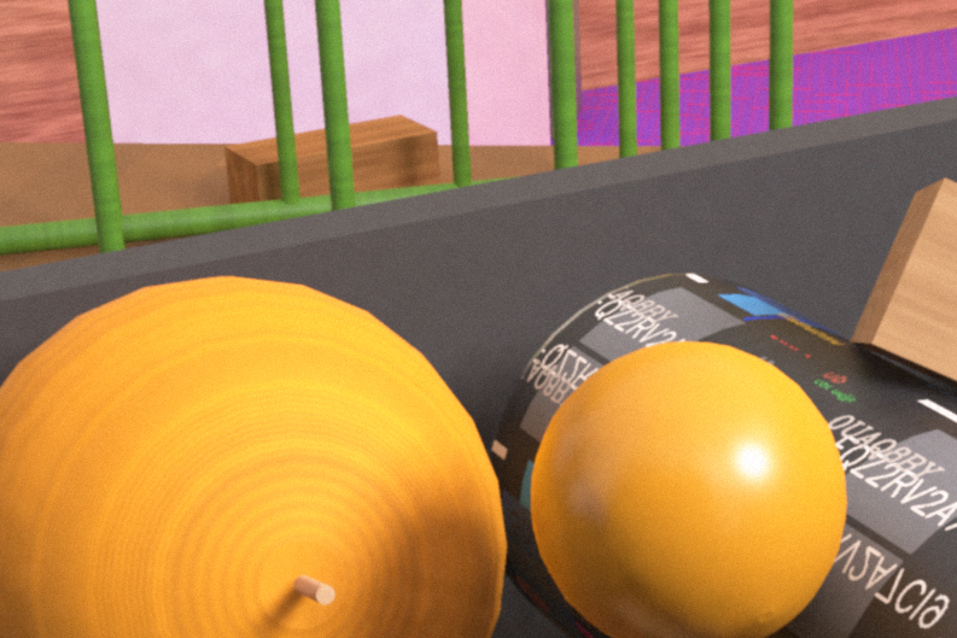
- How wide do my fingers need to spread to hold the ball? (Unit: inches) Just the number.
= 1.5
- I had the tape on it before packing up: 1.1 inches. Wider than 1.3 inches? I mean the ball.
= no
